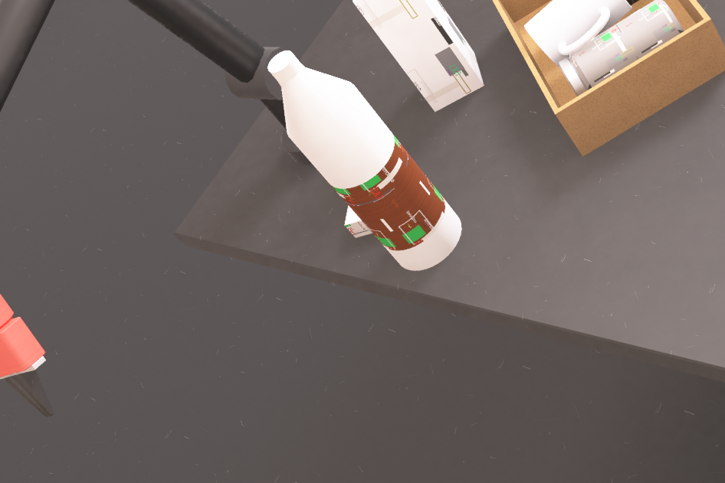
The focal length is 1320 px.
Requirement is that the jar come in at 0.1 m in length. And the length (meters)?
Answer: Approximately 0.14 m.
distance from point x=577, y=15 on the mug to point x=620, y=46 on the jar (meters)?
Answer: Approximately 0.07 m.
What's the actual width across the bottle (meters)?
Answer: Approximately 0.09 m.
